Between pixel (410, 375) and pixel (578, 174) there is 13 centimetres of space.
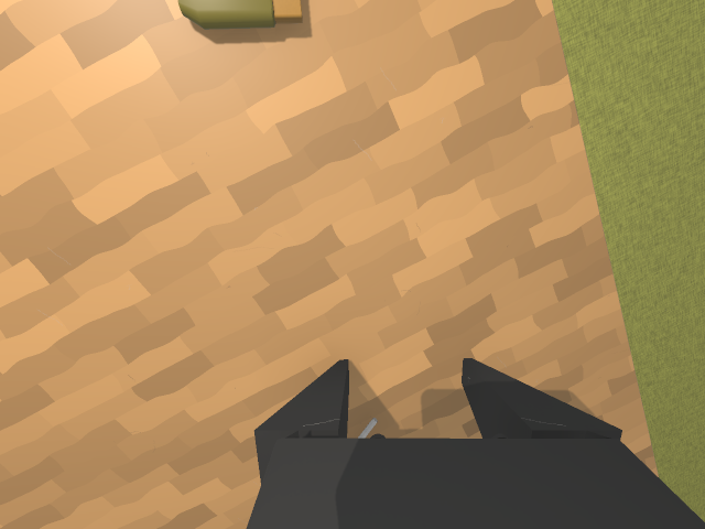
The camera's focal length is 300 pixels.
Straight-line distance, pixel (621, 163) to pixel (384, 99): 139.2 centimetres.
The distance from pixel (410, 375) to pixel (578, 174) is 13 centimetres.
